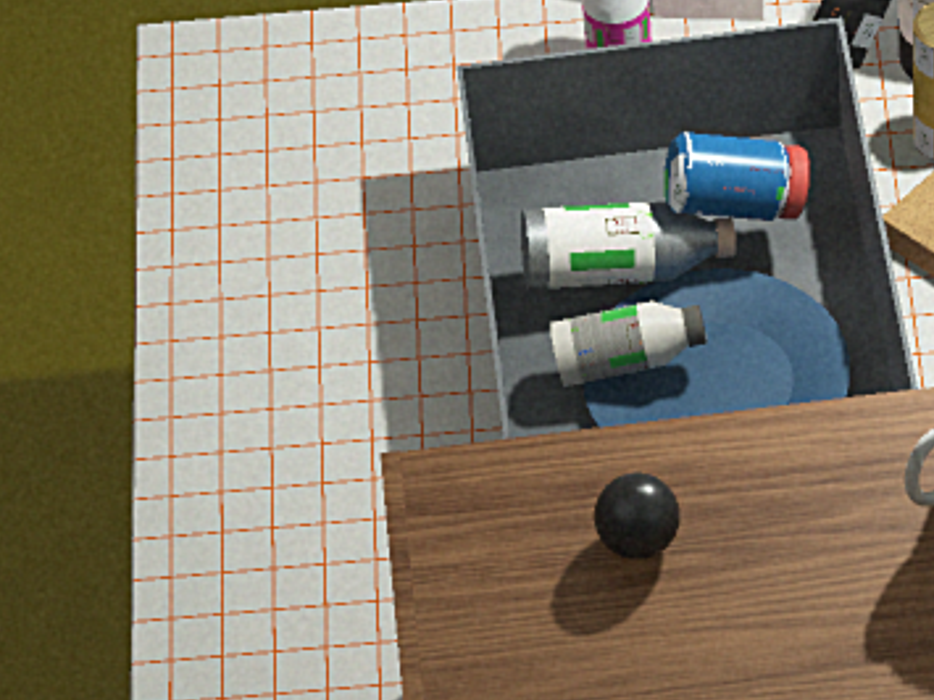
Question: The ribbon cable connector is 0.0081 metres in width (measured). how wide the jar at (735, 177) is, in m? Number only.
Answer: 0.06

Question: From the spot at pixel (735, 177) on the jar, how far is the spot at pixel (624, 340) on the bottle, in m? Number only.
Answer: 0.15

